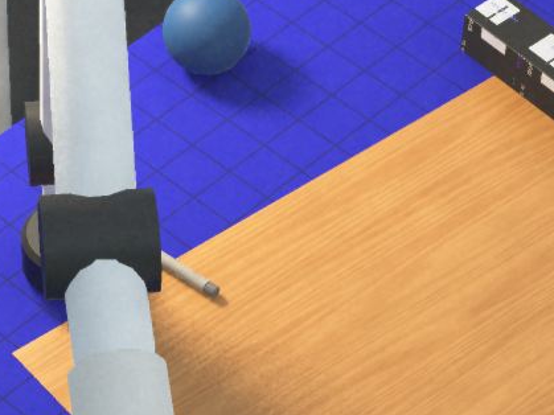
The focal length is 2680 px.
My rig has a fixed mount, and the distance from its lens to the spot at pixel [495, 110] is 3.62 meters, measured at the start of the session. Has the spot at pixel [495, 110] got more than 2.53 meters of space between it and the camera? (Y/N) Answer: Y
